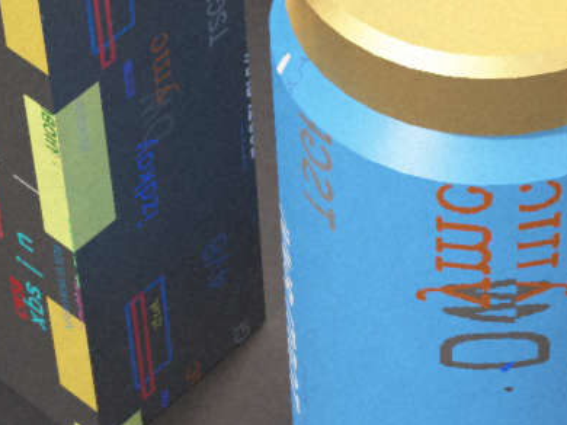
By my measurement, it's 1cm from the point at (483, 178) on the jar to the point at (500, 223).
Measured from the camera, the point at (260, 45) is 60.8cm away.
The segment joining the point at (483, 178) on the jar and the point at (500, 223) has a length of 1cm.
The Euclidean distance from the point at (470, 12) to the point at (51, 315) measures 12.7cm.
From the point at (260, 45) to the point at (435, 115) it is 18.8cm.
